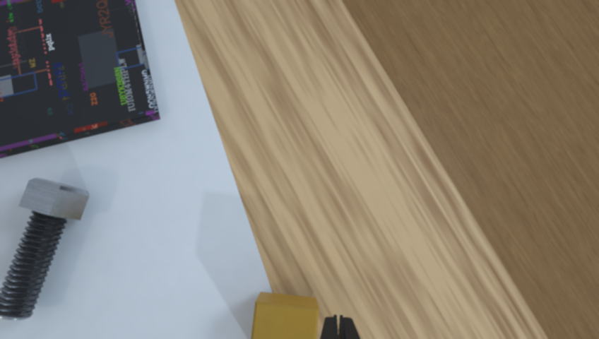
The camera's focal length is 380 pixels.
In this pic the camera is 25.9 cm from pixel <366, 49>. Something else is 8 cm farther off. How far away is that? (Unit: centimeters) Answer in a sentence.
Going by the figure you gave, it's 33.9 cm.
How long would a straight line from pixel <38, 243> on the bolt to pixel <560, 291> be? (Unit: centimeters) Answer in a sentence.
It comes to 114.8 cm.
